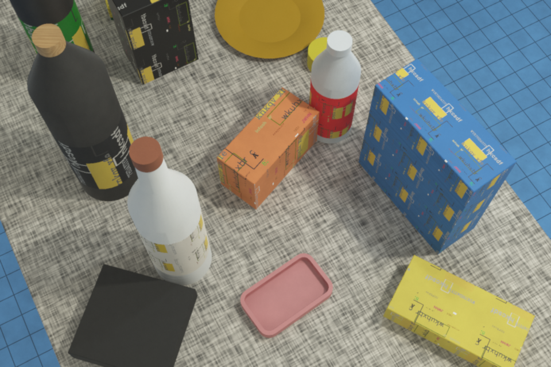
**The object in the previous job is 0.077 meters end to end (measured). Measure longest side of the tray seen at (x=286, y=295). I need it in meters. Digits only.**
0.111

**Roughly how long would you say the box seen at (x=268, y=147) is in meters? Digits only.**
0.155

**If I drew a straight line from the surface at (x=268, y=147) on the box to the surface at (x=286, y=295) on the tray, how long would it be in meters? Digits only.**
0.191

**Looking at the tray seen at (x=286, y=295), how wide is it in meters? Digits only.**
0.069

